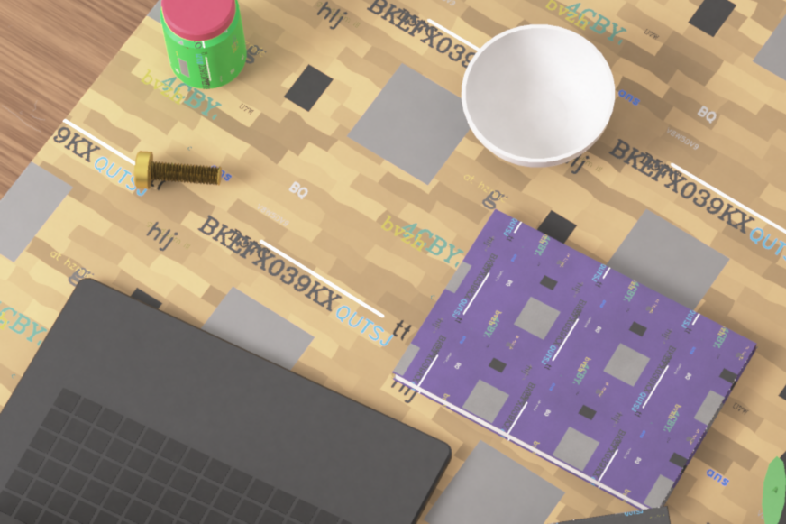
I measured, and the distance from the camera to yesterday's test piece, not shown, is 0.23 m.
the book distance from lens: 3.23 m
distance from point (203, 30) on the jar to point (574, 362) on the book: 0.39 m
